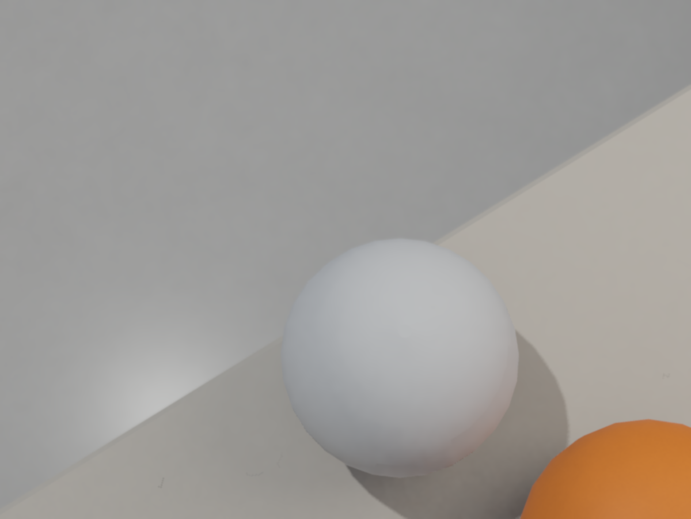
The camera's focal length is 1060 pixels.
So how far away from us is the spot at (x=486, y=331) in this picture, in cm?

27.5 centimeters or so.

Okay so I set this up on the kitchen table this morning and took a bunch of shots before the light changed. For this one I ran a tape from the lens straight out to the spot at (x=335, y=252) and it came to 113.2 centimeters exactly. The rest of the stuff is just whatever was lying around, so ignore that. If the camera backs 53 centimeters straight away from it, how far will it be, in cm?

That would be 166.2 centimeters.

